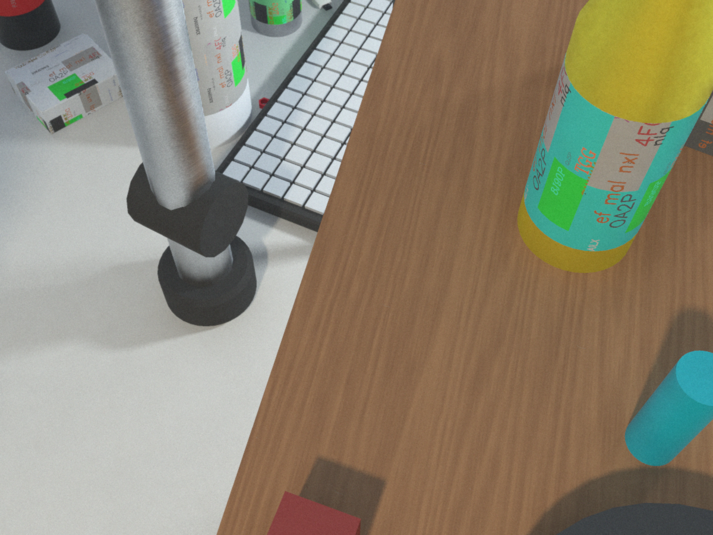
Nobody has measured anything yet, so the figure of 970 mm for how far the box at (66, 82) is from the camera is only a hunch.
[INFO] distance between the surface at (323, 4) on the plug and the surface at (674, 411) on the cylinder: 641 mm
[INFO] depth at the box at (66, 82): 681 mm
